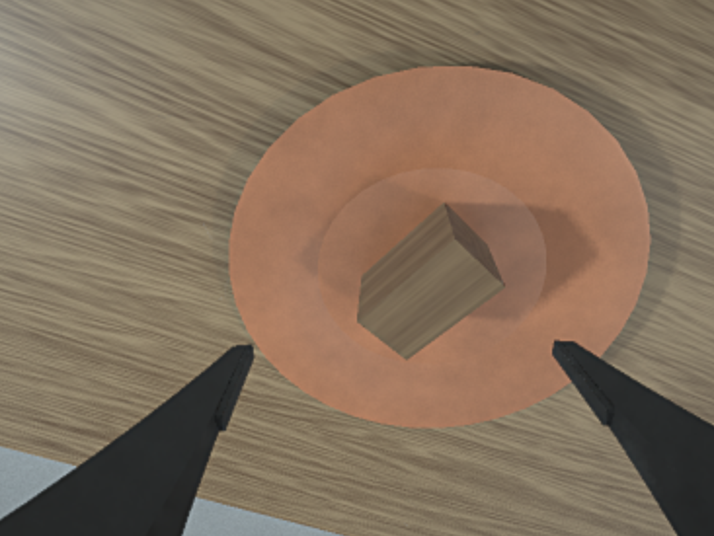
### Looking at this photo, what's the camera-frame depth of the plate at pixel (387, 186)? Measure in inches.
10.5 in.

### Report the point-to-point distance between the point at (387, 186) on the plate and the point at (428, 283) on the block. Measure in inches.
2.7 in.

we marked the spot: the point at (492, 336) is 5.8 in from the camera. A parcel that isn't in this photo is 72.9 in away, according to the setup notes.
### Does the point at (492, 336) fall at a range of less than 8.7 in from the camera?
Yes.

